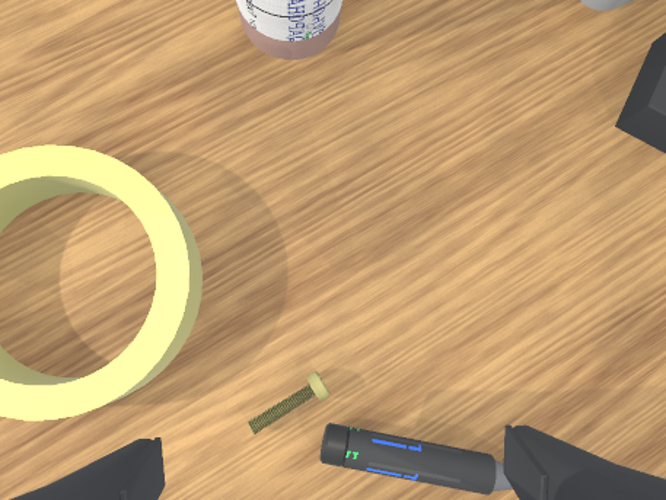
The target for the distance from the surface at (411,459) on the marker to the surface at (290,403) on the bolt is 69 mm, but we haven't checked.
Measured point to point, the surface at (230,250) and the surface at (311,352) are 55 mm apart.
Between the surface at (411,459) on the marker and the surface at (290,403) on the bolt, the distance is 51 mm.
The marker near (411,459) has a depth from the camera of 185 mm.
